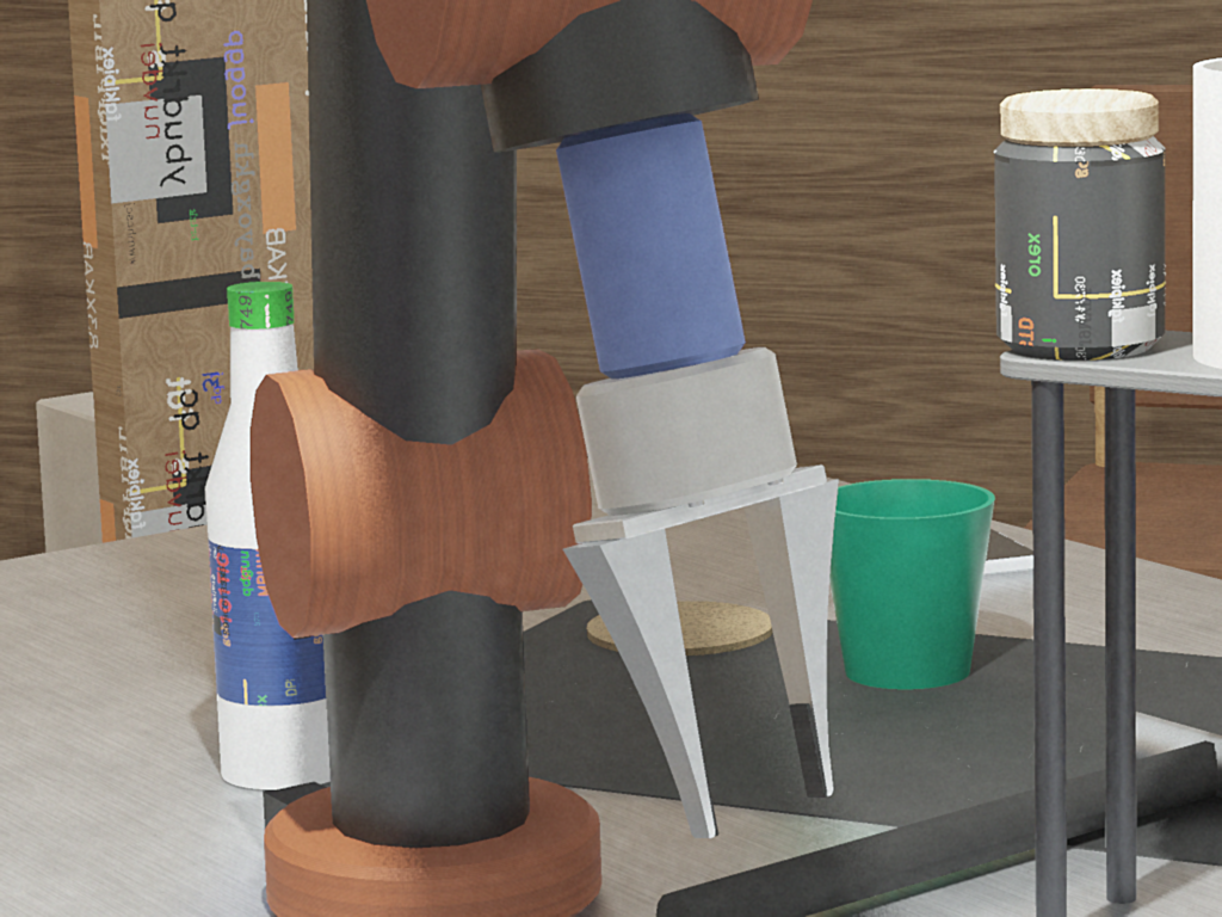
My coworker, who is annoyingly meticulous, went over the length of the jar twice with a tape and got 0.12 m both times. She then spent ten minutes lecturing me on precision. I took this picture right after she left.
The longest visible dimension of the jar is 0.12 m.
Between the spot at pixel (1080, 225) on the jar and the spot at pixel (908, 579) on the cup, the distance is 0.51 m.
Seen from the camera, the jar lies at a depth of 1.58 m.
